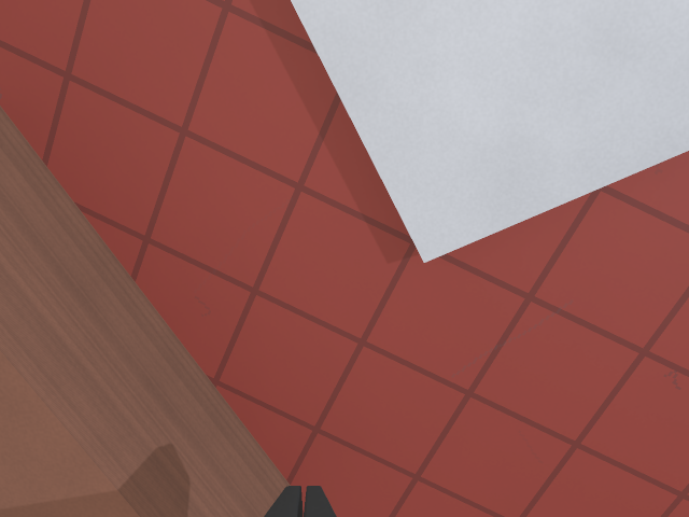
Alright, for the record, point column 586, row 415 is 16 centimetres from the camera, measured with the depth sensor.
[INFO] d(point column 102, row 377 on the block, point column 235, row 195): 5 centimetres
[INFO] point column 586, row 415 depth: 16 centimetres
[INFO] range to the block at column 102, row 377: 14 centimetres
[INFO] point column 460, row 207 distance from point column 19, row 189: 10 centimetres
